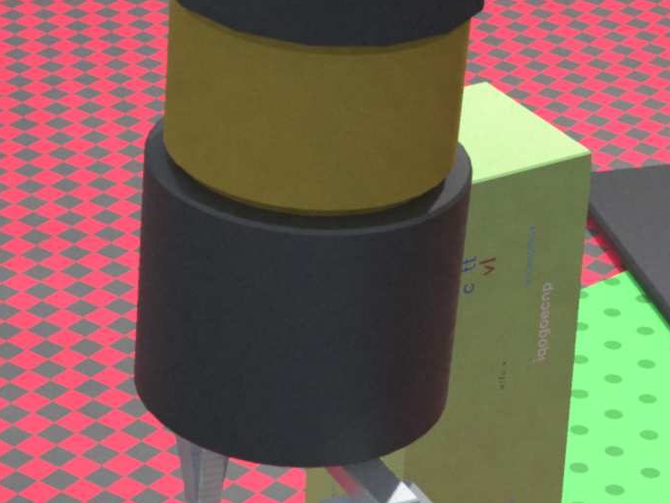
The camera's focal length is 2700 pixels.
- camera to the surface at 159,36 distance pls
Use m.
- 1.529 m.
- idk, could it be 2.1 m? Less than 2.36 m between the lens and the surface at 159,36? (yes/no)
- Yes.
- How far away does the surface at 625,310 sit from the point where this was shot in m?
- 1.264 m.
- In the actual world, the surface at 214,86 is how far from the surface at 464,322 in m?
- 0.401 m.
